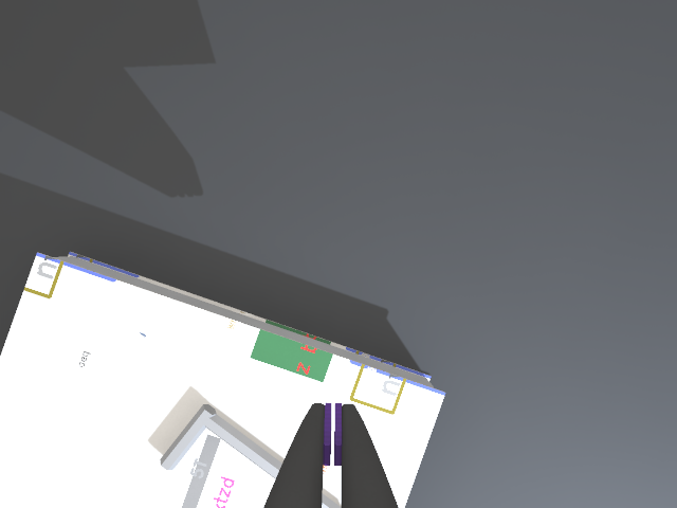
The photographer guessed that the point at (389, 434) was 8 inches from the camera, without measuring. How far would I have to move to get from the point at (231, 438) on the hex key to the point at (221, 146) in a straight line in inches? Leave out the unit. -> 5
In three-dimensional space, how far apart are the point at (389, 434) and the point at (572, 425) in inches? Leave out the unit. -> 4
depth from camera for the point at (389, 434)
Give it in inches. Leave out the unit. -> 7
